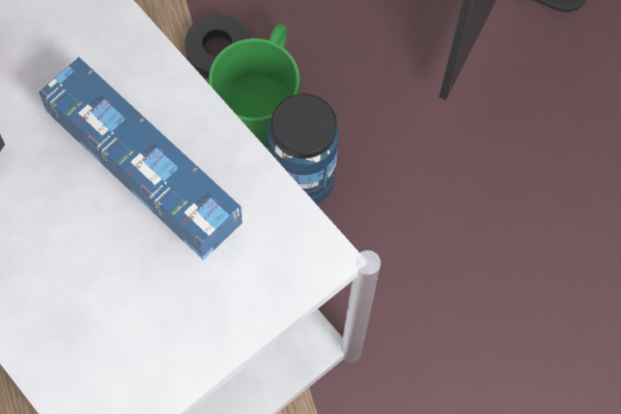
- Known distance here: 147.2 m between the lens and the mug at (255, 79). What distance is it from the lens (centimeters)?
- It looks closer to 147.2 centimetres, so I'd double-check that 147.2 m.
